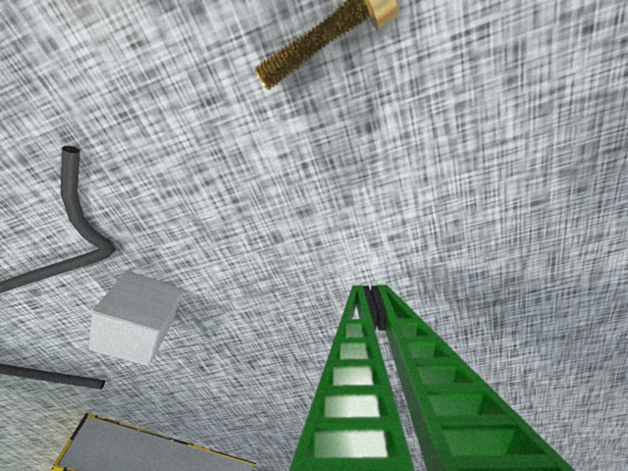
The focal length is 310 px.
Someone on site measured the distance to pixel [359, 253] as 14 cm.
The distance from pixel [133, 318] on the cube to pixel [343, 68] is 13 cm.
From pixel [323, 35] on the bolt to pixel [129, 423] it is 27 cm.
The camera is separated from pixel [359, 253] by 14 cm.
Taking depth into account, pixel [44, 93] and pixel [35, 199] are 5 cm apart.
